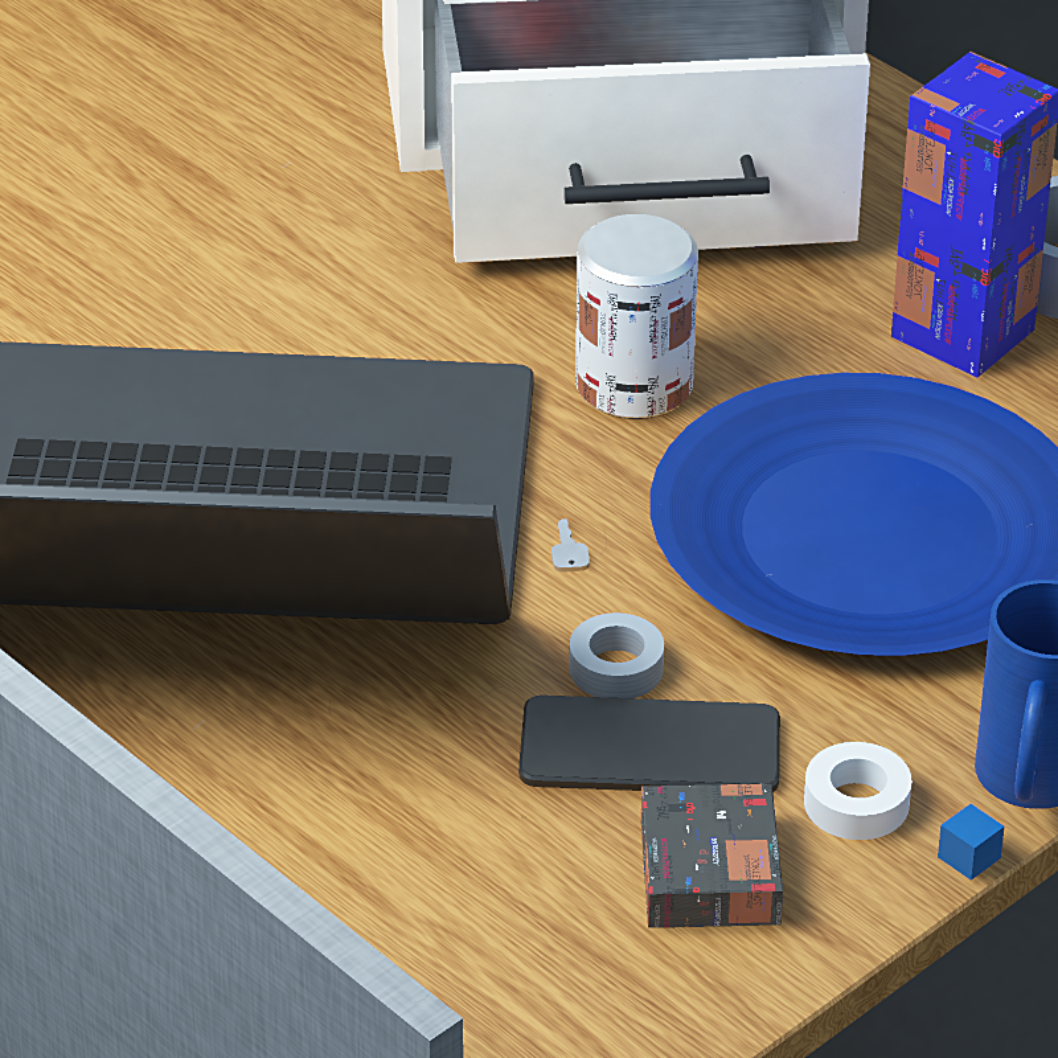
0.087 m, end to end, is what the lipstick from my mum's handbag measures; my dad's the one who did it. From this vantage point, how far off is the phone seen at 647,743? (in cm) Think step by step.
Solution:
True size ≈ 14.5 cm
Endpoints: (521, 740), (779, 749)
Size in pixels = sqrt((779 - 521)^2 + (749 - 740)^2) = 258 px
Focal length ≈ 3830 px
Depth = focal length * true size / size in pixels = 3830 * 14.5 / 258 = 215.3 cm
